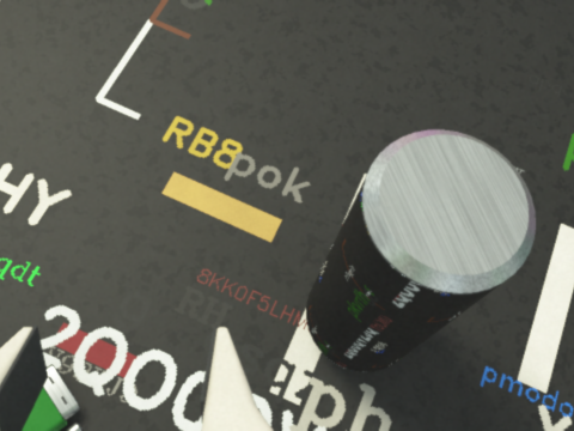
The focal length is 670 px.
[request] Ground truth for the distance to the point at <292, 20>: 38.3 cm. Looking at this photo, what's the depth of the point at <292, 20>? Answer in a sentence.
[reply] The z-distance from the camera to the point at <292, 20> is 38.3 cm.
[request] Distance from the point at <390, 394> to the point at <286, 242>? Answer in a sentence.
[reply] The point at <286, 242> and the point at <390, 394> are 8.6 cm apart.
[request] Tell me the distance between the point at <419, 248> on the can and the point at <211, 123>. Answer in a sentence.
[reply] The distance from the point at <419, 248> on the can to the point at <211, 123> is 18.8 cm.
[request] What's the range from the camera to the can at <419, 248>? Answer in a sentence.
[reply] The z-distance from the camera to the can at <419, 248> is 18.9 cm.
